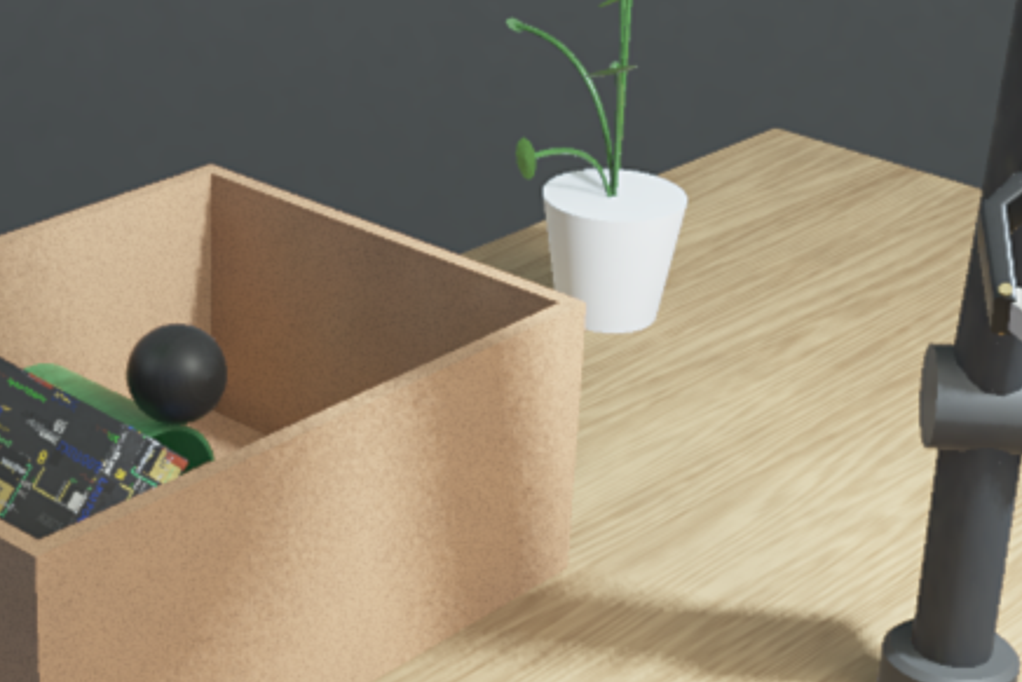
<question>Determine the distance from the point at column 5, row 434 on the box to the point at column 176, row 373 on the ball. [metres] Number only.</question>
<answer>0.1</answer>
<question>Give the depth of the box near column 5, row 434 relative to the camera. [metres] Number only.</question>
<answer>1.25</answer>
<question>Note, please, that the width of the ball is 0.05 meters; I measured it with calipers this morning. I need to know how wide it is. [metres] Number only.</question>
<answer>0.05</answer>
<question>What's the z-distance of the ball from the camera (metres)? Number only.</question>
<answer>1.2</answer>
